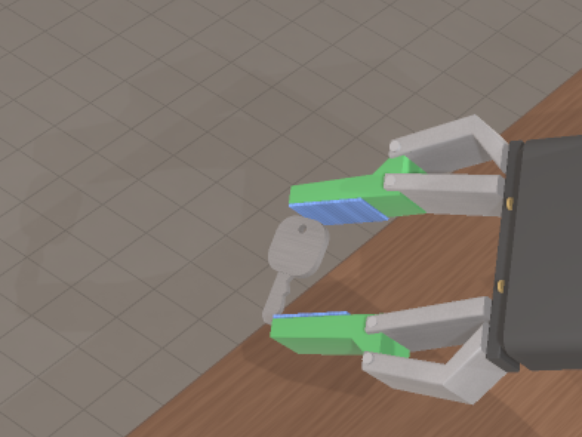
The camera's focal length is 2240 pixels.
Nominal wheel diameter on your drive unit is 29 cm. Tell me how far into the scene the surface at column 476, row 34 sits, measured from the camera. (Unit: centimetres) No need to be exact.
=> Close to 251 cm.
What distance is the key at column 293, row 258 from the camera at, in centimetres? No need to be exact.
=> Around 93 cm.
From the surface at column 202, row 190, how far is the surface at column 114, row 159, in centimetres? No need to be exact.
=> About 9 cm.
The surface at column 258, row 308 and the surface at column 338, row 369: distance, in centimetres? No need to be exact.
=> I get 92 cm.
